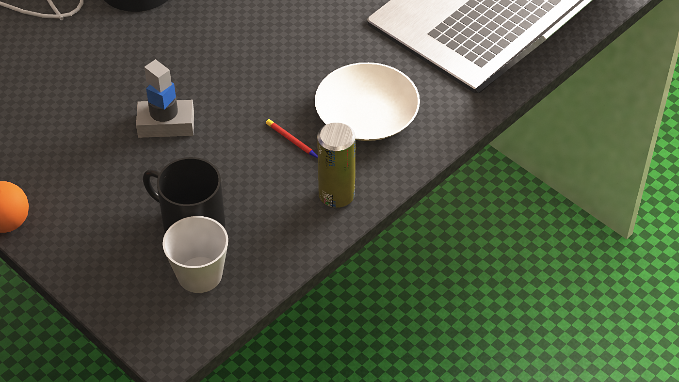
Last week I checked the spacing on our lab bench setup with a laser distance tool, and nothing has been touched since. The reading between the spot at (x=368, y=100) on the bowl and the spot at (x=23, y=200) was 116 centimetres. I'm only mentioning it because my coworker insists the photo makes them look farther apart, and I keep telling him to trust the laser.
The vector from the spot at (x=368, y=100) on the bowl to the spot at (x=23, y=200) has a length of 116 centimetres.
